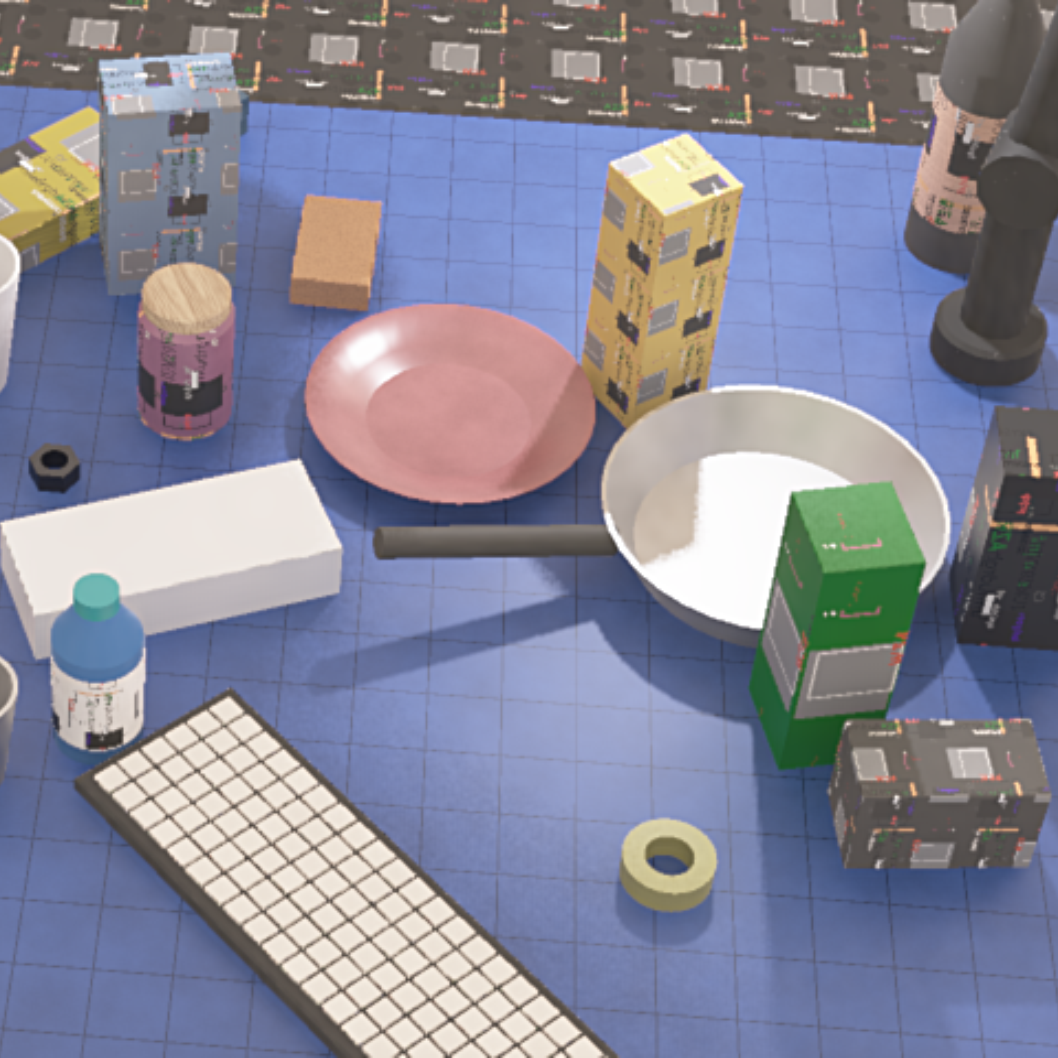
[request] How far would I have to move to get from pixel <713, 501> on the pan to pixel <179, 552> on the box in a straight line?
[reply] 0.39 metres
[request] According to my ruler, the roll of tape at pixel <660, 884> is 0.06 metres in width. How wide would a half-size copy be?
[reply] 0.03 metres
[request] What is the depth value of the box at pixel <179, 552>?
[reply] 2.13 metres
